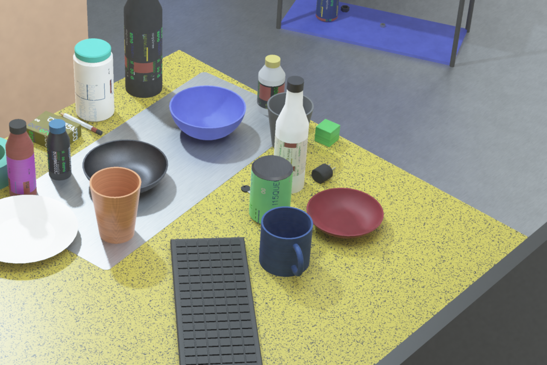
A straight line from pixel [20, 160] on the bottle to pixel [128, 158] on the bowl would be 0.2 m long.
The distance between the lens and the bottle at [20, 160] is 2.3 m.
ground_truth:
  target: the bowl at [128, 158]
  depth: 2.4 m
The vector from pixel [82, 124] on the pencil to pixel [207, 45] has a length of 1.7 m.
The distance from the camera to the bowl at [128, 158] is 2.4 m.
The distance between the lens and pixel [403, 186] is 2.4 m.
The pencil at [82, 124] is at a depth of 2.5 m.
